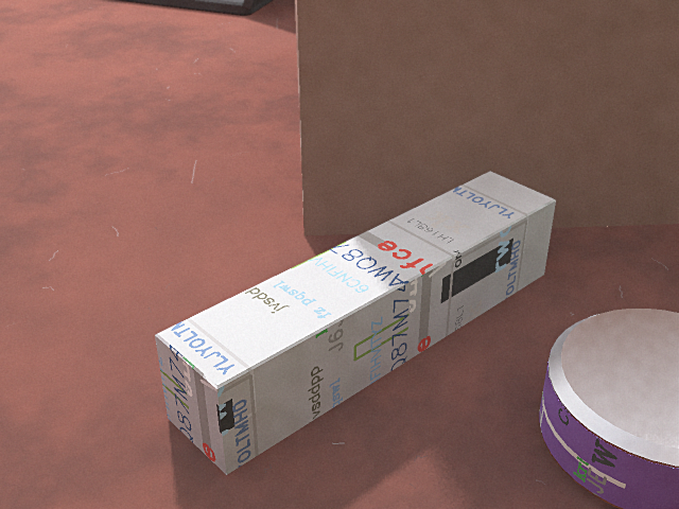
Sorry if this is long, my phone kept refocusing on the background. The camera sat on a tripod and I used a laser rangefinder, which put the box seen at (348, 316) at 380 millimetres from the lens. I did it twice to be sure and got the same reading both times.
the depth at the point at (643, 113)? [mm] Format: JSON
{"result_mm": 501}
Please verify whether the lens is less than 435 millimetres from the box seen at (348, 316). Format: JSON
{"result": true}
